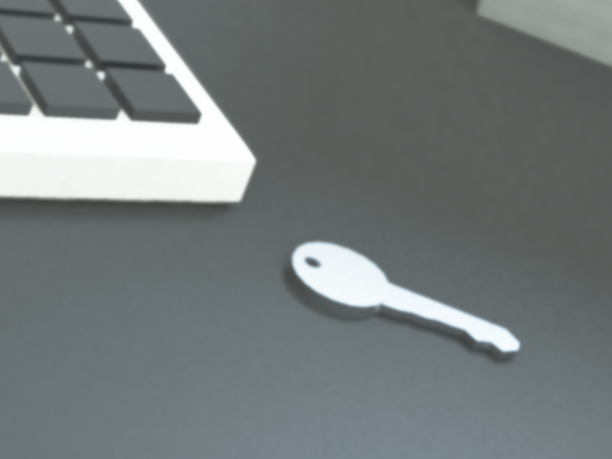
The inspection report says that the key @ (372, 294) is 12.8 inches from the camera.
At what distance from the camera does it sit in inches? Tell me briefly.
The key @ (372, 294) is at a depth of 12.8 inches.

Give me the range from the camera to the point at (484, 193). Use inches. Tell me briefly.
Relative to the camera, the point at (484, 193) sits at a depth of 15.2 inches.

